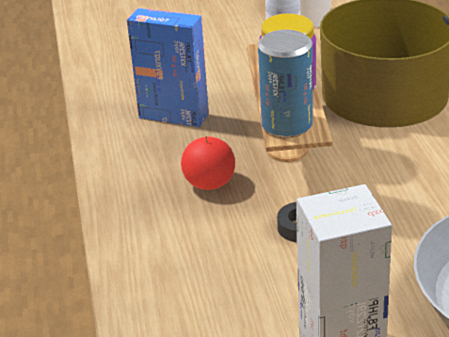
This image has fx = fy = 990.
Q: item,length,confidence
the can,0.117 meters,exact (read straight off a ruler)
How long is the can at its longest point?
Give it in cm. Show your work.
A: Actual span ≈ 11.7 cm (your figure)
There's nothing to calculate: the length is 11.7 cm.
